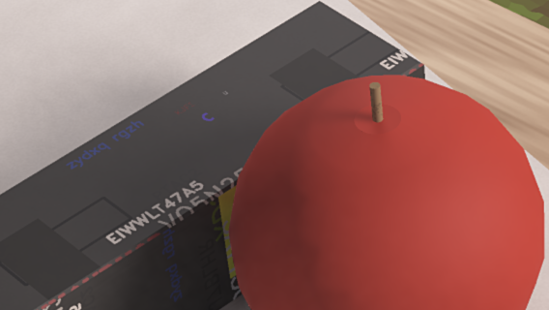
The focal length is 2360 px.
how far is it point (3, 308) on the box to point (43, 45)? approximately 15.7 cm
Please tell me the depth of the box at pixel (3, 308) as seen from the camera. approximately 57 cm
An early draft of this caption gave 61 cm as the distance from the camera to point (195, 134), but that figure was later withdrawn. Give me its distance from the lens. approximately 61.3 cm
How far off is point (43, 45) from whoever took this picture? approximately 71.1 cm
